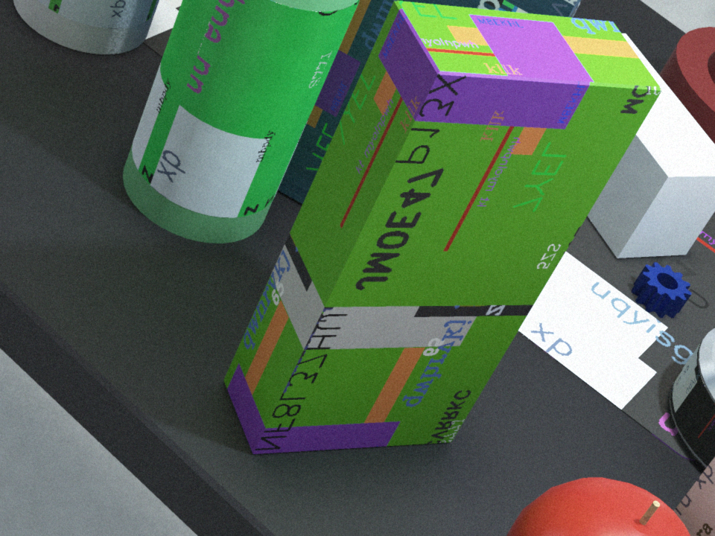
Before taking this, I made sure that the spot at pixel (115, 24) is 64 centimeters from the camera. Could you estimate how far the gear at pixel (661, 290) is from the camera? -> approx. 64.9 centimeters
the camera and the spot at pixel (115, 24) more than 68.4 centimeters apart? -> no
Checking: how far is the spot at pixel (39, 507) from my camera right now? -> approx. 139.1 centimeters
